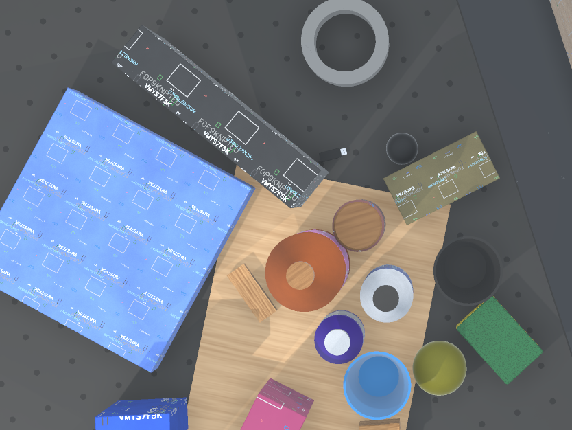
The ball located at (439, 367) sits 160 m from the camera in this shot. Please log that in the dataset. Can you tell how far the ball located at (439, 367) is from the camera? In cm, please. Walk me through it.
160 m can't be right, so I'll go by the picture.
Physical size ≈ 6.4 cm
Edge pixels: (413, 368), (466, 368)
Size in pixels = 466 − 413 = 53 px
Focal length ≈ 1820 px
Depth = focal length × physical size ÷ size in pixels = 1820 × 6.4 ÷ 53 = 219.8 cm
